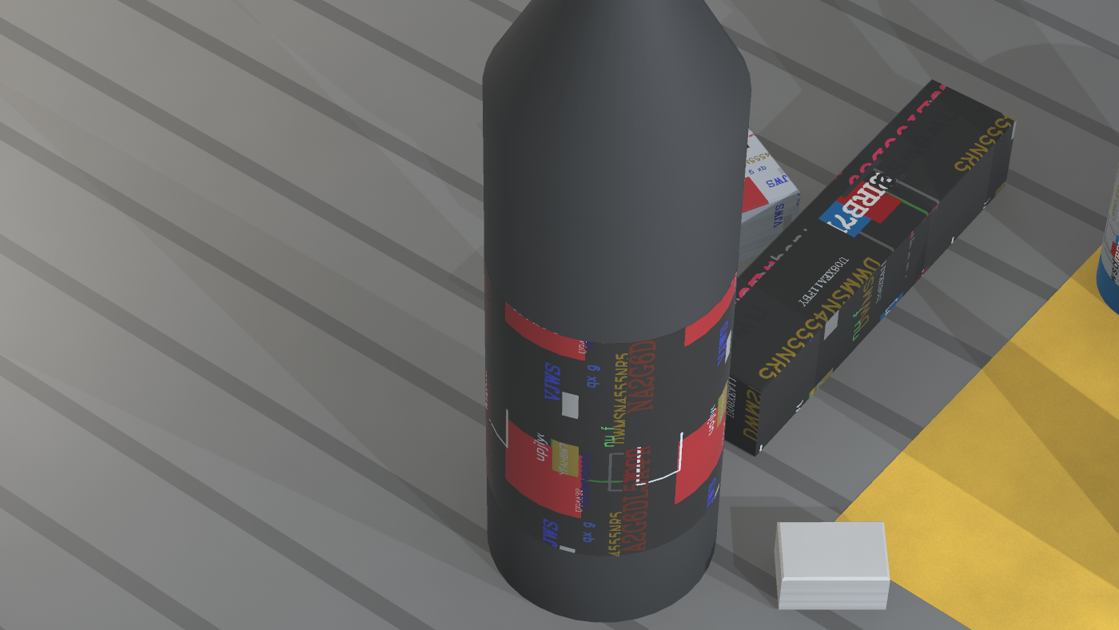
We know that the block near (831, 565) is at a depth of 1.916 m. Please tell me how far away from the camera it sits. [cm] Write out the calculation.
Distance ~ 191.6 cm (as stated)
Answer: 191.6 cm
